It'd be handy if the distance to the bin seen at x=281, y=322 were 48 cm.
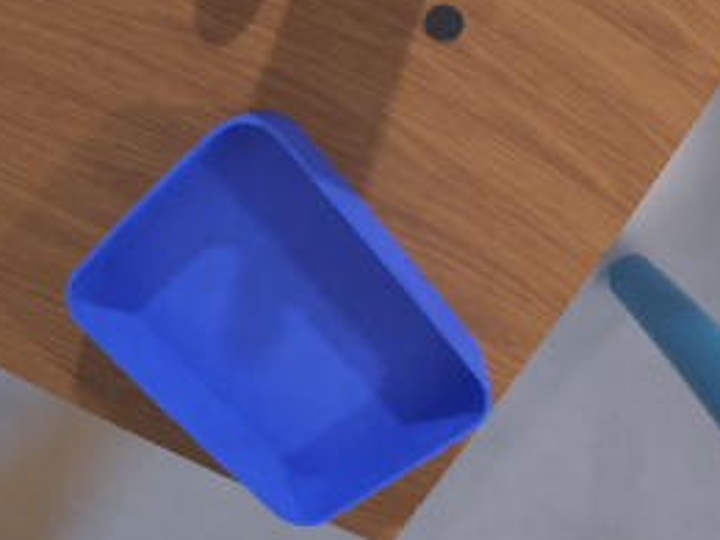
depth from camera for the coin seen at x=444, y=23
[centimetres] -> 37.6 cm
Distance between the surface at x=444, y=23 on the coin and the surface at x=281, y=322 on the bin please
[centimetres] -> 22.4 cm
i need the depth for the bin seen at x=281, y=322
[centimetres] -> 44.1 cm
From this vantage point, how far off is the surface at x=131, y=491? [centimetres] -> 127 cm
